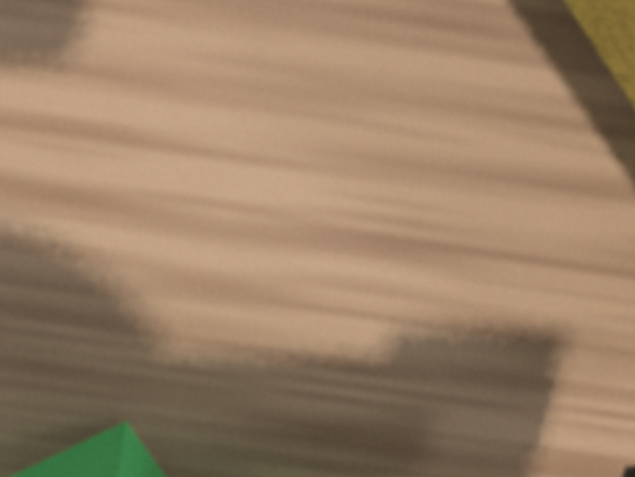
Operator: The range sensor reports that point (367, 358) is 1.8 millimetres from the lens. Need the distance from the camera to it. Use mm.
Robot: Roughly 114 millimetres. The 1.8 millimetres figure must have the wrong number or unit.
